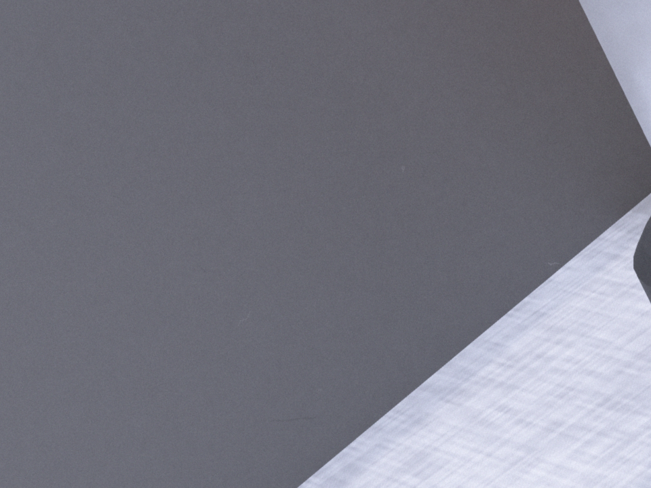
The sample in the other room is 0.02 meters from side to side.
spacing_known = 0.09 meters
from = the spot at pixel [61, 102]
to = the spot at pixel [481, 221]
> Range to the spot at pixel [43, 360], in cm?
The camera is 61.1 centimeters from the spot at pixel [43, 360].
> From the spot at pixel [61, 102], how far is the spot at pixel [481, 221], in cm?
9 centimeters
